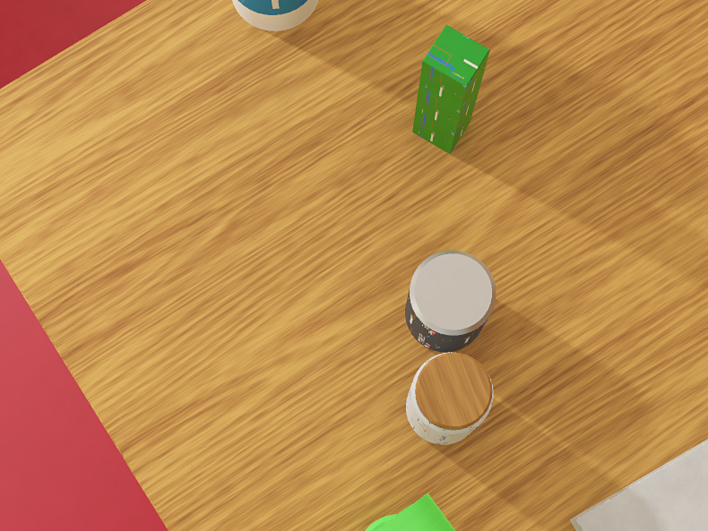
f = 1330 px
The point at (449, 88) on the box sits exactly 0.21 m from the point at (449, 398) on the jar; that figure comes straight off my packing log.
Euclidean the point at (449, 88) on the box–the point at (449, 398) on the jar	0.21 m
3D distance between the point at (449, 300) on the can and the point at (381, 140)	0.18 m
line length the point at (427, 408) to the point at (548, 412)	0.15 m
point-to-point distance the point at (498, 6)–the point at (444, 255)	0.25 m
